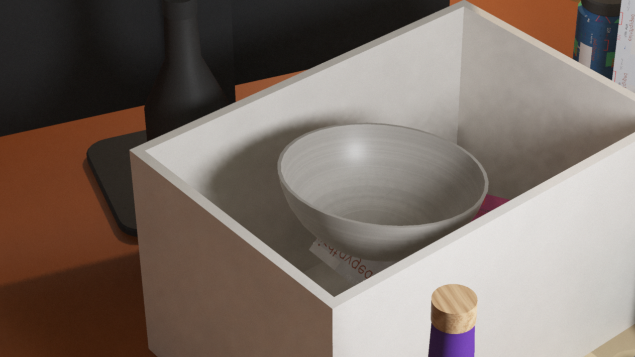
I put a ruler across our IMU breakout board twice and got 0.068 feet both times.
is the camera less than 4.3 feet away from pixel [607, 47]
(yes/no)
no
